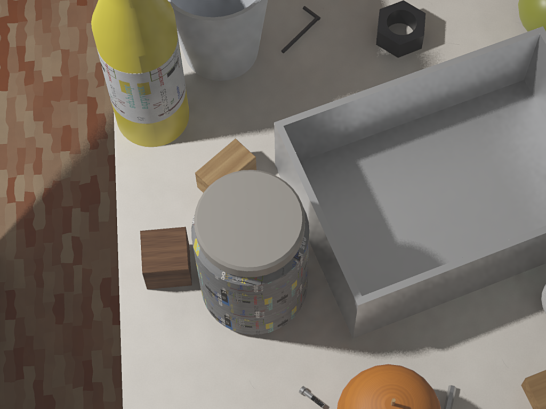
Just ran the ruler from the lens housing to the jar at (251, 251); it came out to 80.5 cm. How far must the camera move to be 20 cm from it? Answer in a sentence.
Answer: It works out to 60.5 cm.
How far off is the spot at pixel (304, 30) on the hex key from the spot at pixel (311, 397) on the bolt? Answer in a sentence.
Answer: It comes to 31.8 cm.
